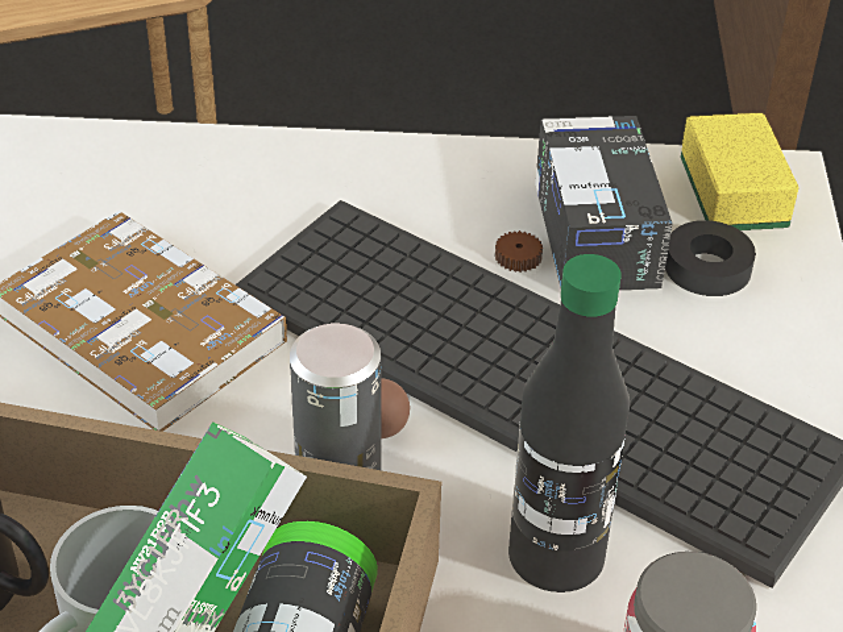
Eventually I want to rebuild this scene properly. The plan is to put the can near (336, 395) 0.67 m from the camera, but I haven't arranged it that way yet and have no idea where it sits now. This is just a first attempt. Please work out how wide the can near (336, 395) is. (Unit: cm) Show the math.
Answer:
Distance from the camera ≈ 89.0 cm
Opposite edges: (291, 396), (380, 396)
Size in the image = 380 − 291 = 89 px
Focal length ≈ 1530 px
Real size = distance from the camera × size in the image / focal length = 89.0 × 89 / 1530 = 5.2 cm
